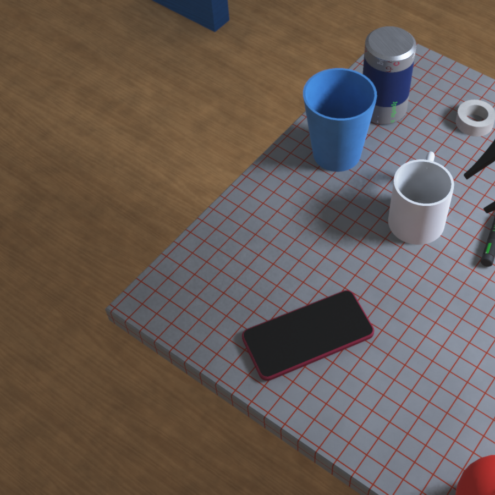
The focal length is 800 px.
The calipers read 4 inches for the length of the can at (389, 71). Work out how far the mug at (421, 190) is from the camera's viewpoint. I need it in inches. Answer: approx. 31.2 inches
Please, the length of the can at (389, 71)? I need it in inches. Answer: 4 inches
